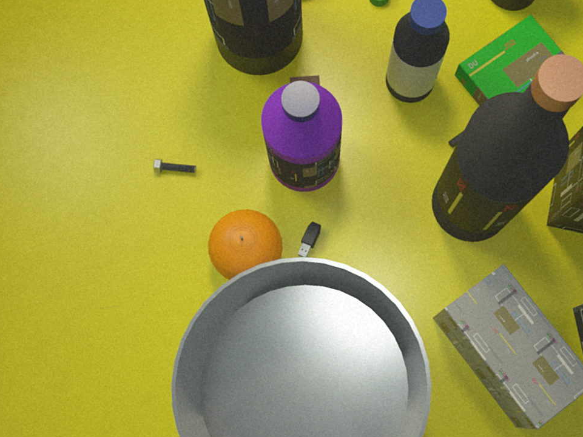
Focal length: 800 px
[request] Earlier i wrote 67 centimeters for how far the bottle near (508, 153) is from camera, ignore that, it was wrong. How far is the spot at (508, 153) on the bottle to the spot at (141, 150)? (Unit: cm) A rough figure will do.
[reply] 38 centimeters
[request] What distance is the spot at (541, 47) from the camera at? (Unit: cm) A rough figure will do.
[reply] 77 centimeters
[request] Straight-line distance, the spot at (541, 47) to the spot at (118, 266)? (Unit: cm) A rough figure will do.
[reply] 46 centimeters
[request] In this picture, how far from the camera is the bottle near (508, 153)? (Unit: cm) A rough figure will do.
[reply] 55 centimeters
